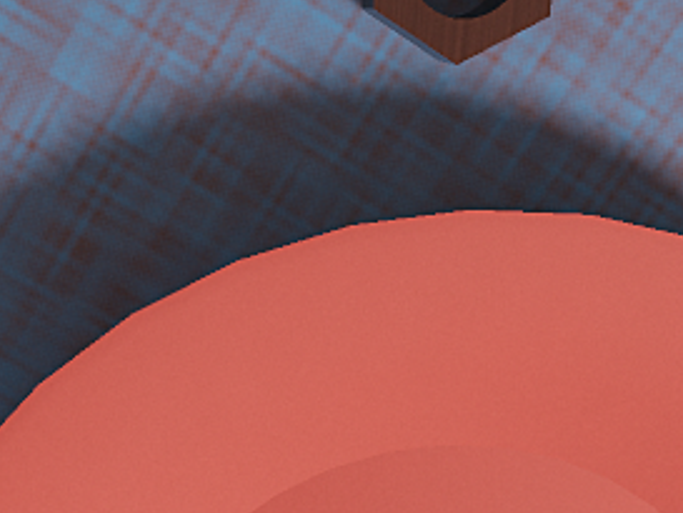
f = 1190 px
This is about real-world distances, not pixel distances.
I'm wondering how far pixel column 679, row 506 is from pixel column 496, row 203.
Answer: 6.1 centimeters
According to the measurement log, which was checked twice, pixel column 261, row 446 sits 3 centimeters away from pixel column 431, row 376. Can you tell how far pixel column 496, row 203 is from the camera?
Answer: 19.9 centimeters
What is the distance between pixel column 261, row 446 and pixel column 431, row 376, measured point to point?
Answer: 3 centimeters
